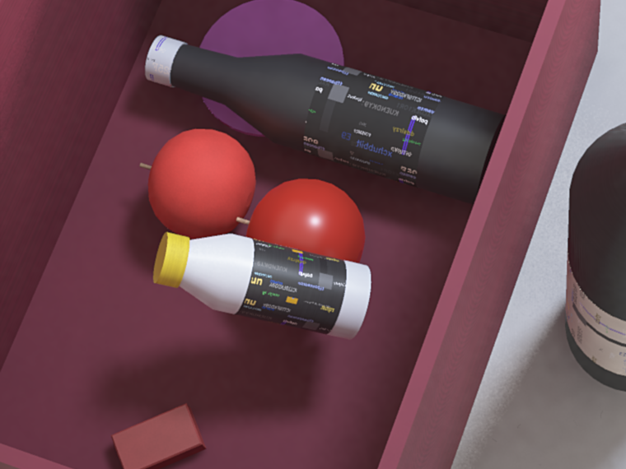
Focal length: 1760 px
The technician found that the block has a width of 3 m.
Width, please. That 3 m doesn't fit this picture. I'd estimate 3 cm.
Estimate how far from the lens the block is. 107.9 cm
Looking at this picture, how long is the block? 5.2 cm
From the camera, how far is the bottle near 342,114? 108.9 cm
